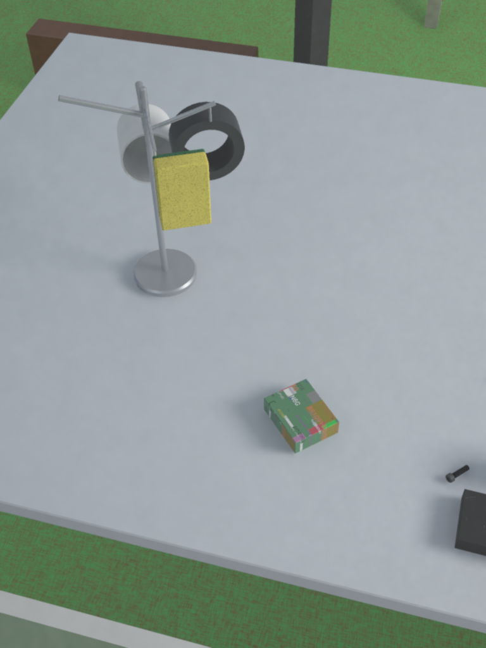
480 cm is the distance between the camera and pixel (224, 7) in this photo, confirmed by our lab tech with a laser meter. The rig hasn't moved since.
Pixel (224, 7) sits 480 cm from the camera.
